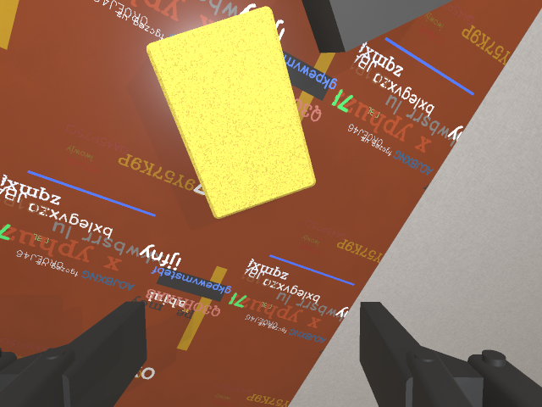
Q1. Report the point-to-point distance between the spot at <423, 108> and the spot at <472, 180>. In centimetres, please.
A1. Roughly 96.8 centimetres.

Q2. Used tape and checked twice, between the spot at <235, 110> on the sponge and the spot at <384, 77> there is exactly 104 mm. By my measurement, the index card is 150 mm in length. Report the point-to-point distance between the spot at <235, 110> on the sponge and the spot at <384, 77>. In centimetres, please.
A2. I'll go with the given 10.4 centimetres.

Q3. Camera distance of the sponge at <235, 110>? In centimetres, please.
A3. That's 18.6 centimetres.

